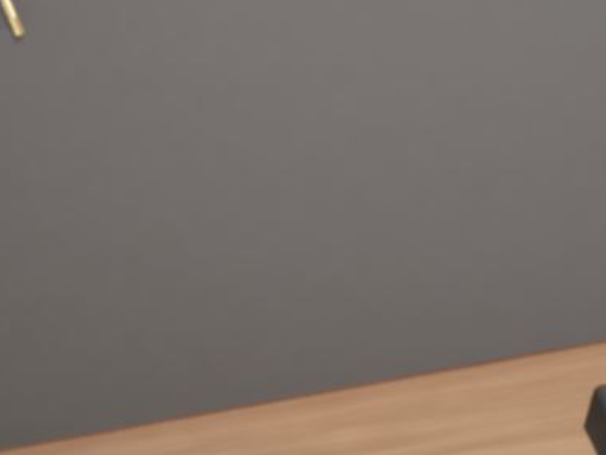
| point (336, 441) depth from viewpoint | 58.5 cm |
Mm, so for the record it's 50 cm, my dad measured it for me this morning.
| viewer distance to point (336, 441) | 50 cm |
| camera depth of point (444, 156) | 41.6 cm |
